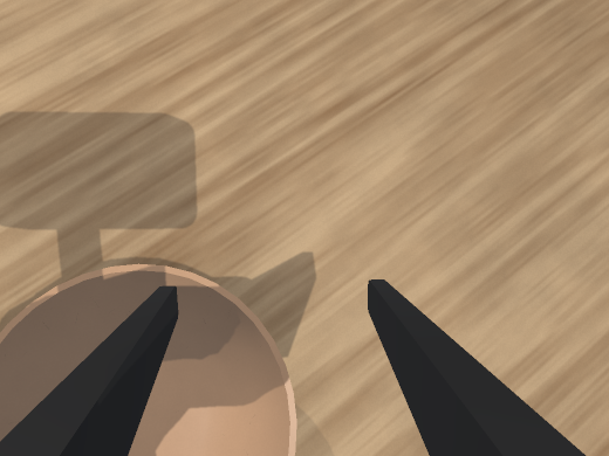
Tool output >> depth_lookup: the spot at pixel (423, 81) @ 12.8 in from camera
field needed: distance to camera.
12.8 in
